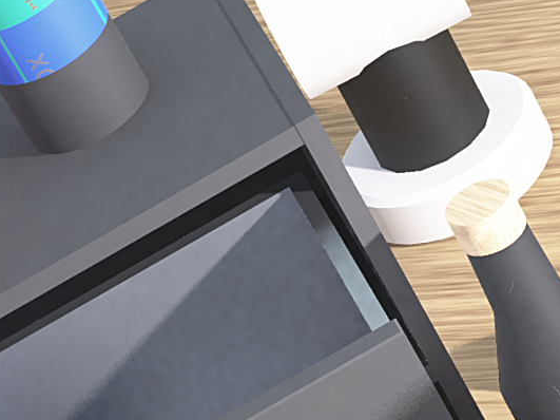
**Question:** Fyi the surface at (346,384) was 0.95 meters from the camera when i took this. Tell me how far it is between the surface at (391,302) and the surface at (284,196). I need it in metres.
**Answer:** 0.09

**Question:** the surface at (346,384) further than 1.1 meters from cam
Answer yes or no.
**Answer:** no

